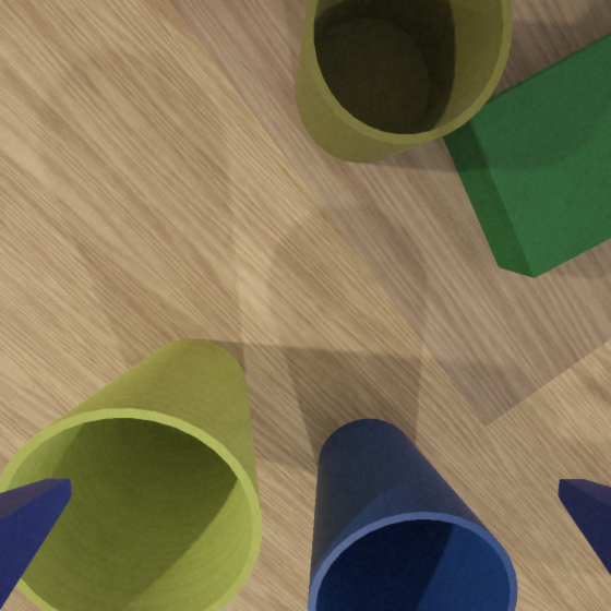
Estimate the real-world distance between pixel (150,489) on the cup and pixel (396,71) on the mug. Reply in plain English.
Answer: The segment joining pixel (150,489) on the cup and pixel (396,71) on the mug has a length of 22.4 cm.
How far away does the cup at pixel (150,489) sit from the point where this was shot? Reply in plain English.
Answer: The camera depth at the cup at pixel (150,489) is 20.6 cm.
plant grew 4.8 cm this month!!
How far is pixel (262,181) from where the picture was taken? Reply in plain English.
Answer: The distance between the lens and pixel (262,181) is 22.4 cm.
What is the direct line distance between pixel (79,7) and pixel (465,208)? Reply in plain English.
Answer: Pixel (79,7) and pixel (465,208) are 20.4 cm apart.
